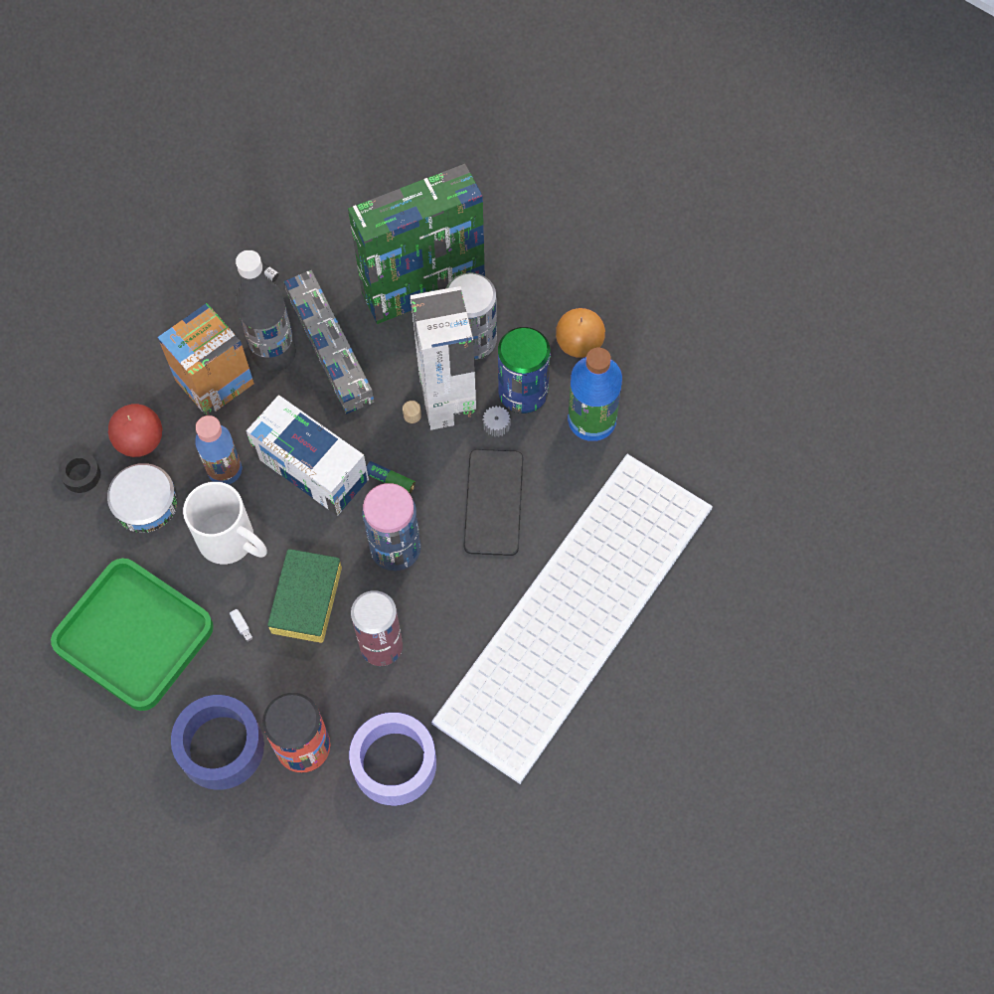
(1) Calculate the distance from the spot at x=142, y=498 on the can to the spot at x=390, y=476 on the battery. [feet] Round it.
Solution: 1ft
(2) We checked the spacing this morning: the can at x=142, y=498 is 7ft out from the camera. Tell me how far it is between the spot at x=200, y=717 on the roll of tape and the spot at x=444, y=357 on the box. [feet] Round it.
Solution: 2ft
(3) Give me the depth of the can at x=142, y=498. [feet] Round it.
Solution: 7ft
